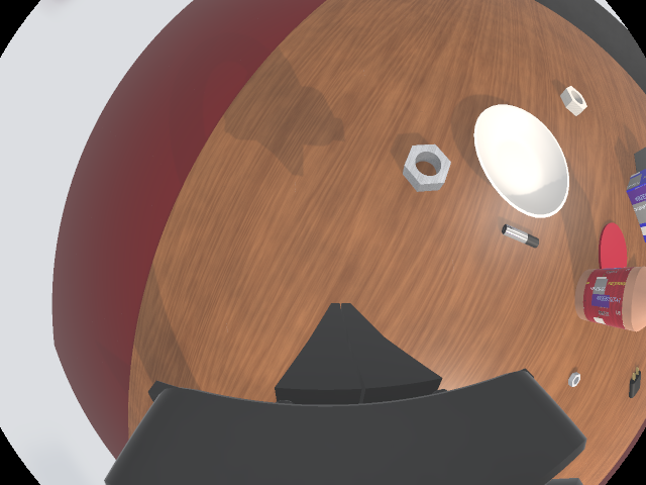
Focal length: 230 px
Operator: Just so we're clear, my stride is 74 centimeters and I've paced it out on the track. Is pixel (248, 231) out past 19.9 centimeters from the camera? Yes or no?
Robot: Yes
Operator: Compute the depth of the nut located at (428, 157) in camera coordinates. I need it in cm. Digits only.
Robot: 19.1
